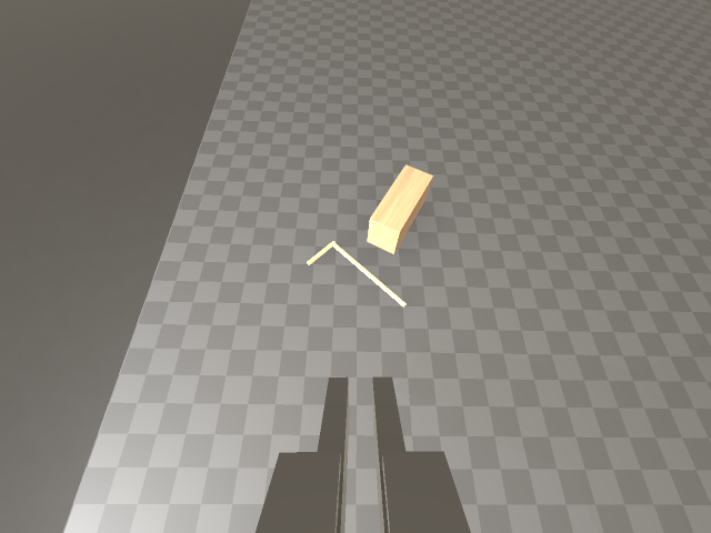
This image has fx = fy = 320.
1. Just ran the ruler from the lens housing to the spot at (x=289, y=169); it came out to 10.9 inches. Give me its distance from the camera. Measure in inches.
10.9 inches.
